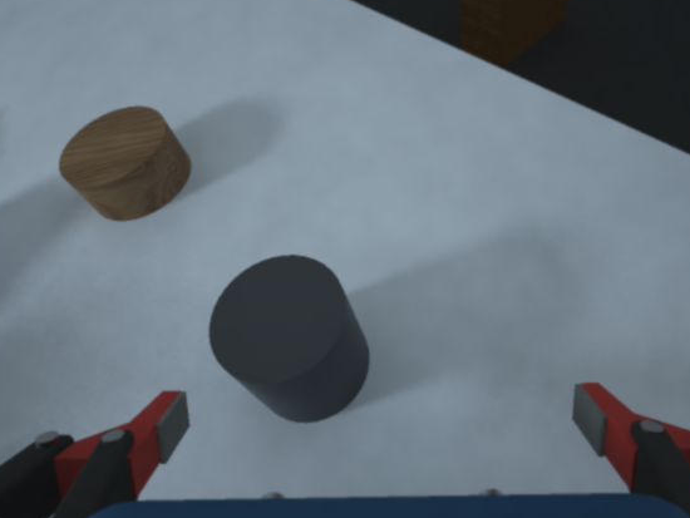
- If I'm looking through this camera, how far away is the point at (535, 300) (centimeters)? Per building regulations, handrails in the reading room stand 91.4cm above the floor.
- About 17.9cm
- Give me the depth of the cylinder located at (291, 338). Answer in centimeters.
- About 14.7cm
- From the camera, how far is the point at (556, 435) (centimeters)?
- About 15.3cm
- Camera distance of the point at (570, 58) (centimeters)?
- About 160.8cm
